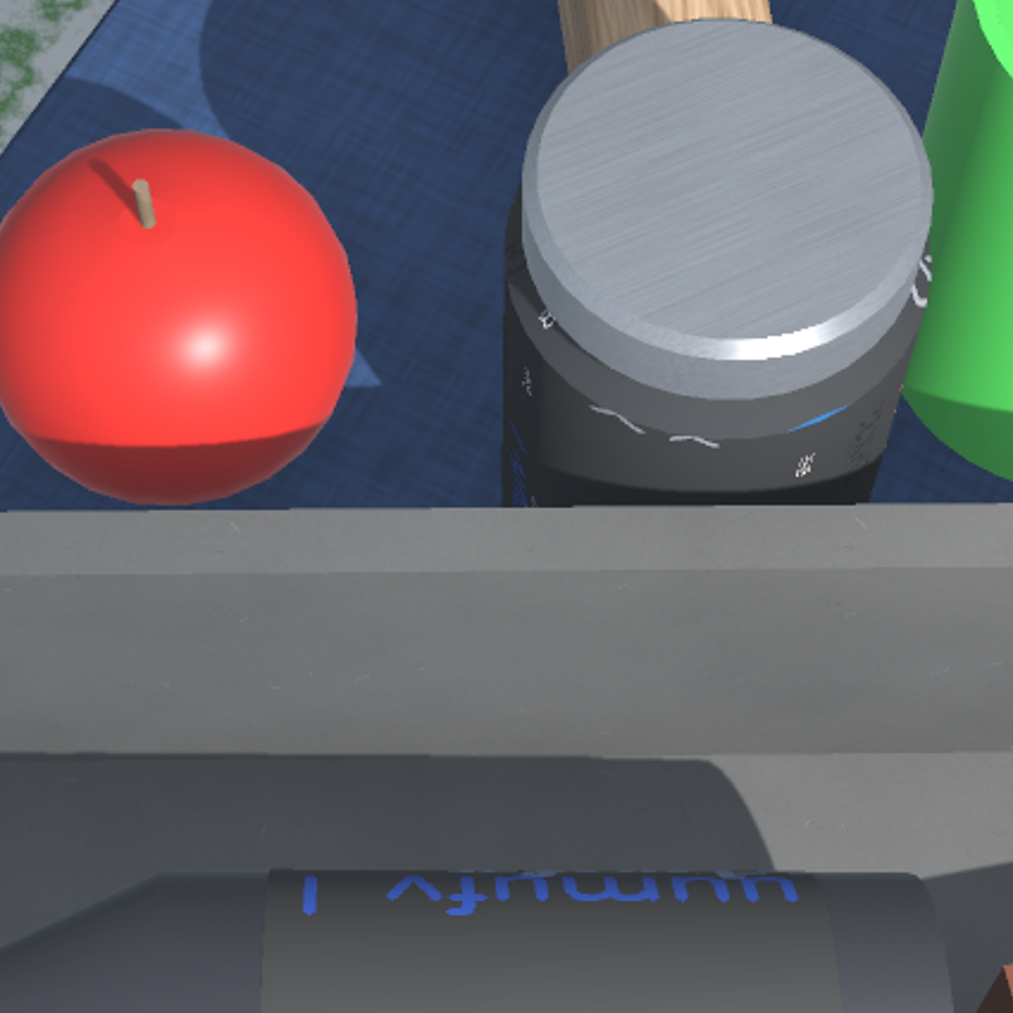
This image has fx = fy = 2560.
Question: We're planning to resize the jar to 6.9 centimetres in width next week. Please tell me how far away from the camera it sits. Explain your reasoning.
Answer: True size ≈ 6.2 cm
Opposite edges: (504, 263), (930, 263)
Size in pixels = 930 - 504 = 426 px
Depth = focal length × true size / size in pixels = 2560 × 6.2 / 426 = 37.3 cm
